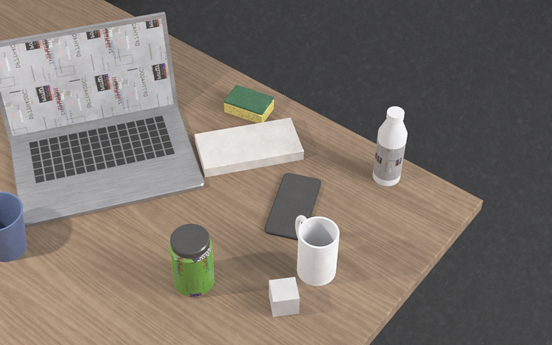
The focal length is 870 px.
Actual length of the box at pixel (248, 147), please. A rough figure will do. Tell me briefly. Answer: 20 cm, roughly.
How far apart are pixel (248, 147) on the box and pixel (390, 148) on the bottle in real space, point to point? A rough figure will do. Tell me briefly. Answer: It's about 28 cm.
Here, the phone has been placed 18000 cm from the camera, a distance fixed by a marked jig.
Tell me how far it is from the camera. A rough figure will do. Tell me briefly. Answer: 18000 cm can't be right. It looks like about 158 cm.
